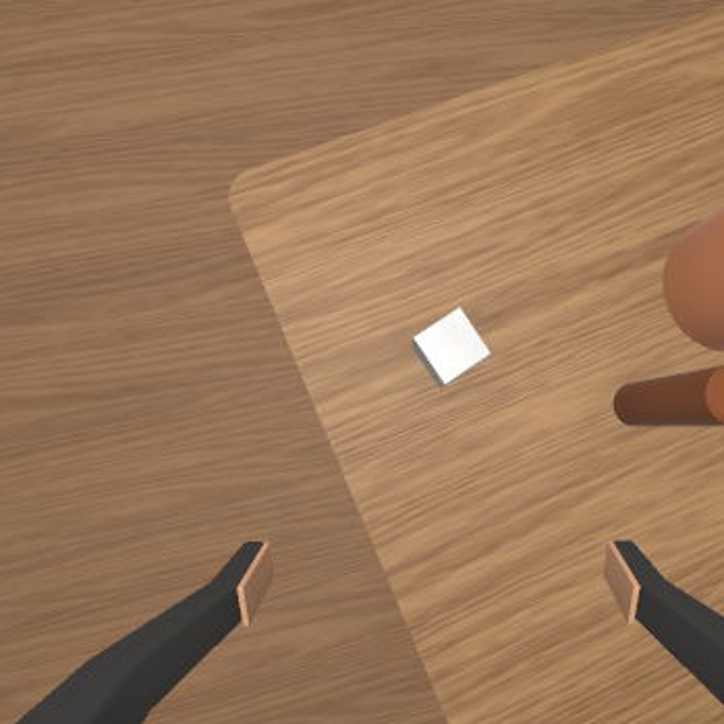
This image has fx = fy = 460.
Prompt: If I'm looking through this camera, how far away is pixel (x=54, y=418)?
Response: Depth: 262 mm.

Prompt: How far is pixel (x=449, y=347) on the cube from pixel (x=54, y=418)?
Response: Roughly 200 mm.

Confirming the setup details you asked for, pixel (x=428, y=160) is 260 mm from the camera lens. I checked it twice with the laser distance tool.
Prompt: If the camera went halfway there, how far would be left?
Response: That would be 130 mm.

